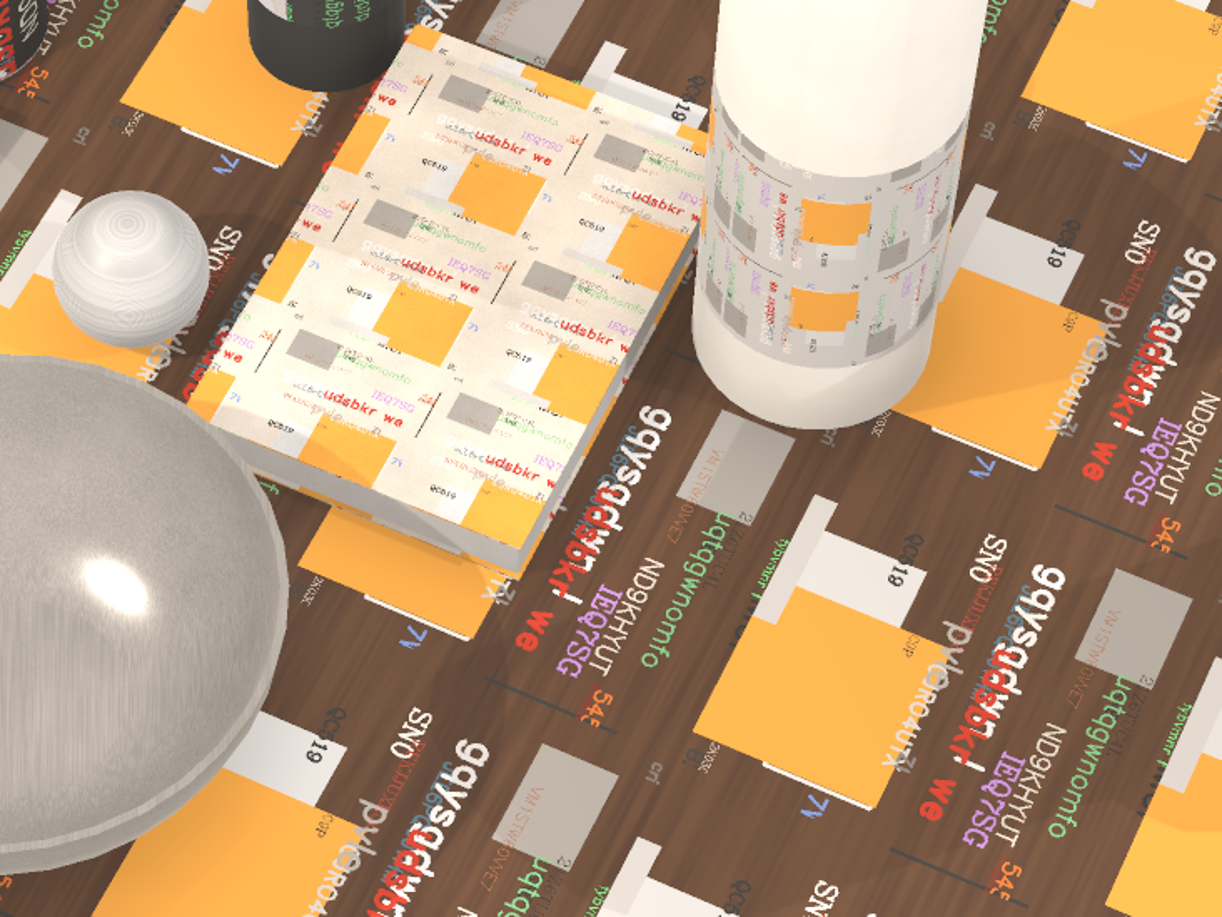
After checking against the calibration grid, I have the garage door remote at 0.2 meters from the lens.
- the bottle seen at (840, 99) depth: 1.5 meters
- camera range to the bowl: 1.6 meters
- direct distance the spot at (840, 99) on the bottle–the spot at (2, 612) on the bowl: 0.35 meters
